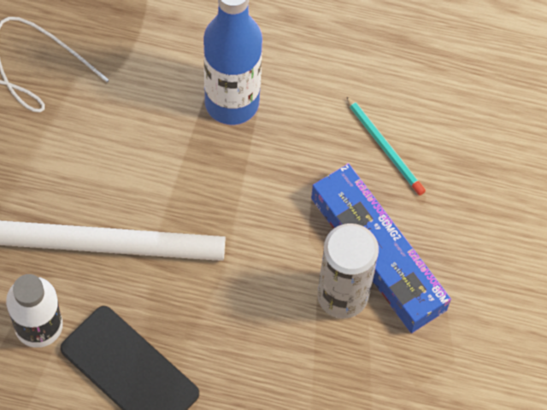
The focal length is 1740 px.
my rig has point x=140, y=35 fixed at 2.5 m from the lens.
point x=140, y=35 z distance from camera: 2.5 m
